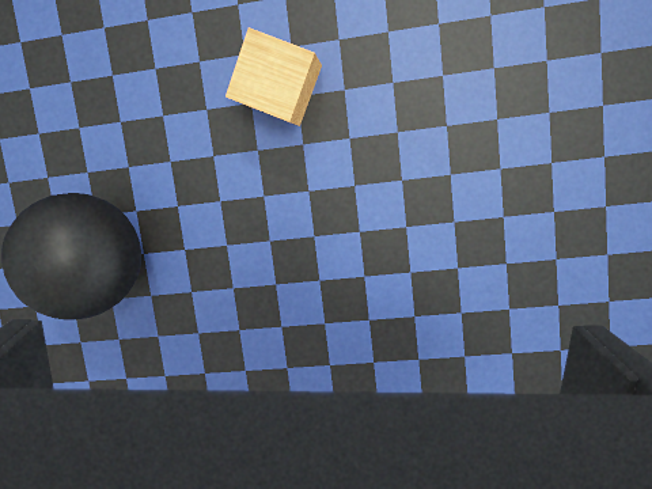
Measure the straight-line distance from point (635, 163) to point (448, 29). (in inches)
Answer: 4 inches
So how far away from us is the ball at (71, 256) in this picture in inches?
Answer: 8 inches
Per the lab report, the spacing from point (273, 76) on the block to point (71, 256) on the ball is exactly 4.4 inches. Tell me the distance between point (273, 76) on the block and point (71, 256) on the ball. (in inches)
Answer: 4.4 inches
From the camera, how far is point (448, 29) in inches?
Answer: 9 inches
